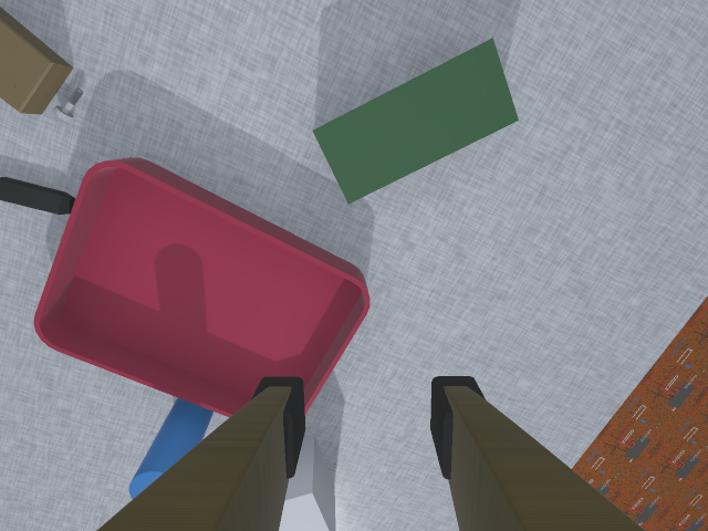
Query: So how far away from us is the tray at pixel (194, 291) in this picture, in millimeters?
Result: about 272 millimeters
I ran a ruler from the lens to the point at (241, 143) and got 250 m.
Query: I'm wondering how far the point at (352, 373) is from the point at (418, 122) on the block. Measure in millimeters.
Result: about 187 millimeters
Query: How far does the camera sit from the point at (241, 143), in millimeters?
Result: About 247 millimeters, going by the photo. Is 250 m a typo?
